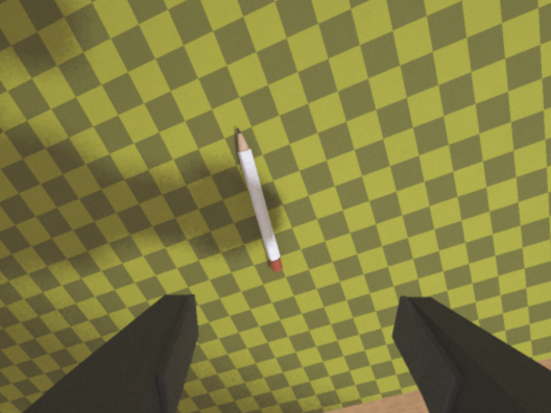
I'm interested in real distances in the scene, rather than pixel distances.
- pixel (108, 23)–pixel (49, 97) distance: 2.1 inches.
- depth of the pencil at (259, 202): 6.9 inches.
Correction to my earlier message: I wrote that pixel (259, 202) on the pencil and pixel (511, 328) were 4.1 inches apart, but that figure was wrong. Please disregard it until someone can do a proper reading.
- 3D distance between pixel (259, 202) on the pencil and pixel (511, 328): 8.3 inches.
